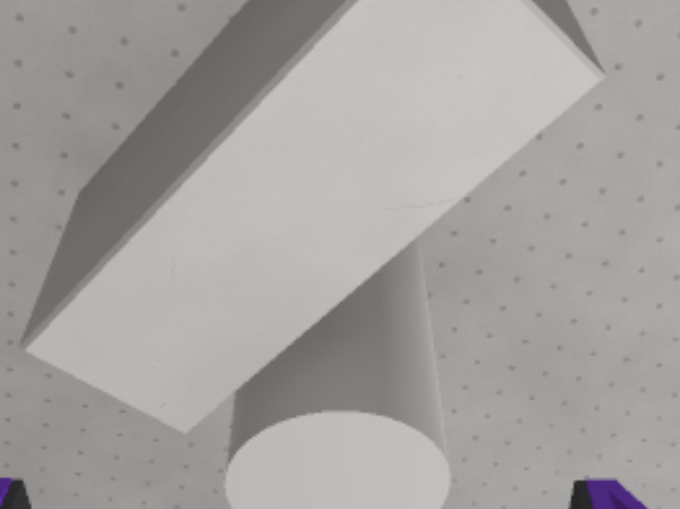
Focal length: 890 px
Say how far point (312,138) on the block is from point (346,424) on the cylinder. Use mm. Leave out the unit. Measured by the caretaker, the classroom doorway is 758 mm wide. 66
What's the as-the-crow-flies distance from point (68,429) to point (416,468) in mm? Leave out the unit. 165
